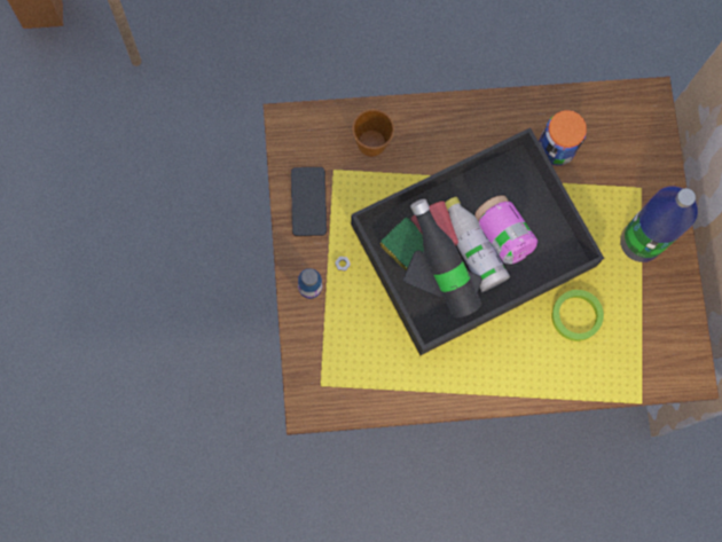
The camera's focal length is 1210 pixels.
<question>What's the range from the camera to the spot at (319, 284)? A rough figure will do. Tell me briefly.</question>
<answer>Estimated at 2.3 metres.</answer>
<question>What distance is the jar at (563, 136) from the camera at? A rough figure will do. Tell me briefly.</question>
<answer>2.4 metres, roughly.</answer>
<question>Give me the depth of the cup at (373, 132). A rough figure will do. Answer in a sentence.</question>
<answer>I'd estimate 2.5 metres.</answer>
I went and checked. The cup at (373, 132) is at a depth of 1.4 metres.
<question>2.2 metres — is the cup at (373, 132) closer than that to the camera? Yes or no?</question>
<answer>yes</answer>
